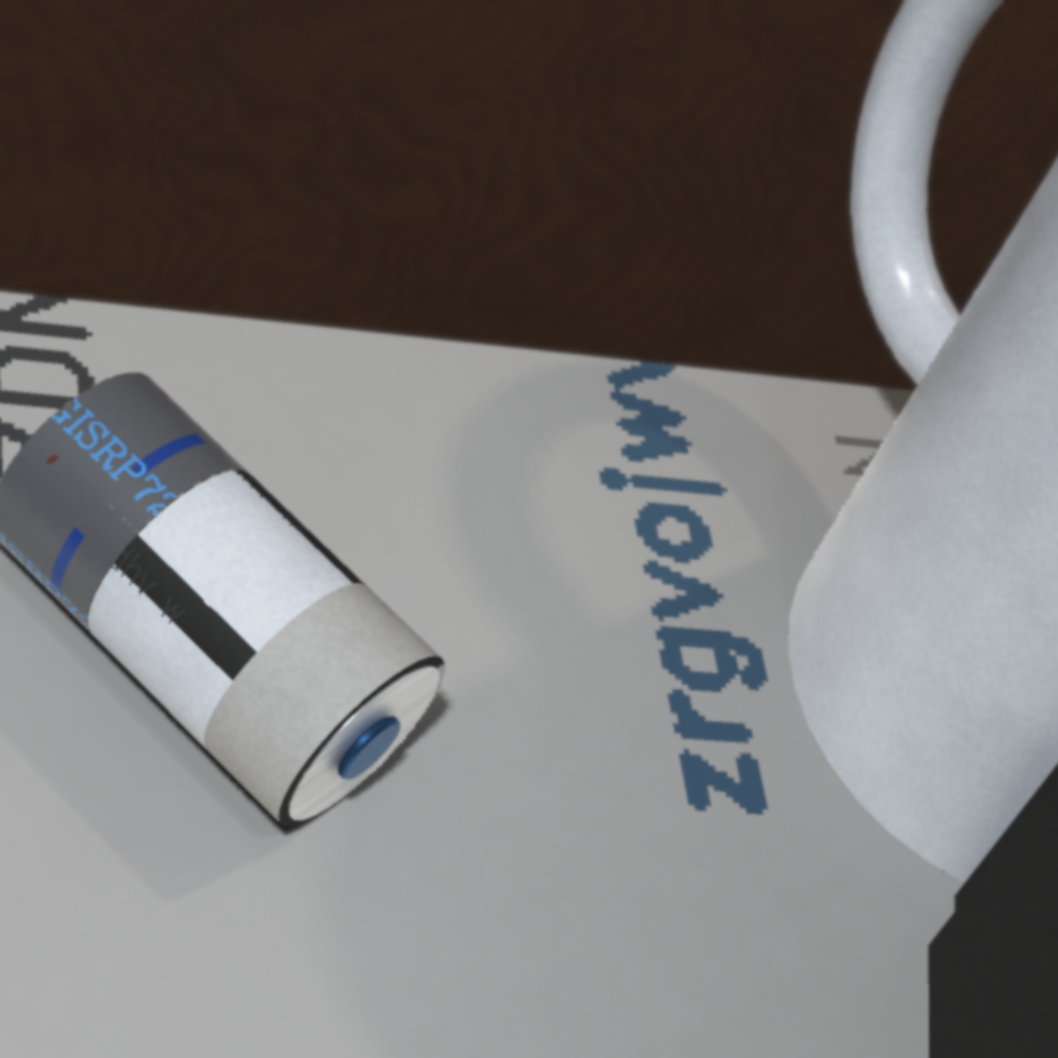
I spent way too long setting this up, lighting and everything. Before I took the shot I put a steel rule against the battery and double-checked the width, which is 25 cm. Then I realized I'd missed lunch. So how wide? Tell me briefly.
Roughly 25mm. The 25 cm figure must have the wrong number or unit.
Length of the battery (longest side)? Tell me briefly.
I'd say 54mm.
